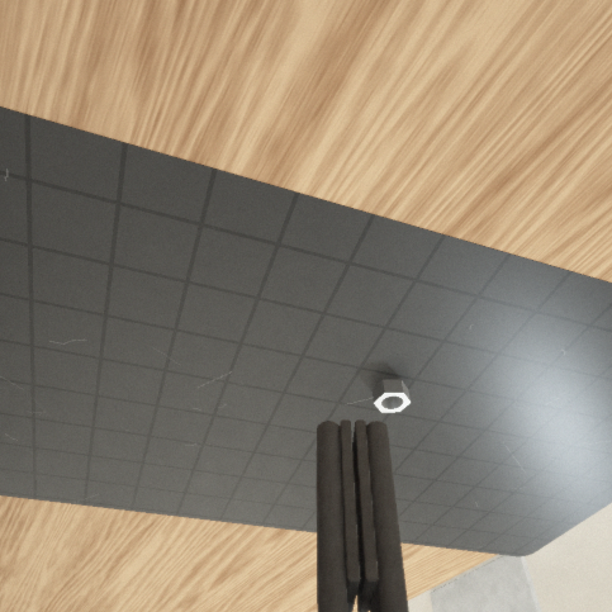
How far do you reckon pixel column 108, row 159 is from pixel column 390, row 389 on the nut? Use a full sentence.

The straight-line distance between pixel column 390, row 389 on the nut and pixel column 108, row 159 is 16.1 centimeters.

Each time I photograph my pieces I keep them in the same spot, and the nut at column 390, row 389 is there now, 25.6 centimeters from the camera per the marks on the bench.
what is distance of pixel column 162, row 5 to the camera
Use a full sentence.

The camera is separated from pixel column 162, row 5 by 14.6 centimeters.

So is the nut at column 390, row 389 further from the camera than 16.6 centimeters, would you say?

Yep

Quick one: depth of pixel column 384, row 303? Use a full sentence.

Relative to the camera, pixel column 384, row 303 sits at a depth of 22.5 centimeters.

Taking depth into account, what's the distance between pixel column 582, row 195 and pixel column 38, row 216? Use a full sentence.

Pixel column 582, row 195 and pixel column 38, row 216 are 19.7 centimeters apart.

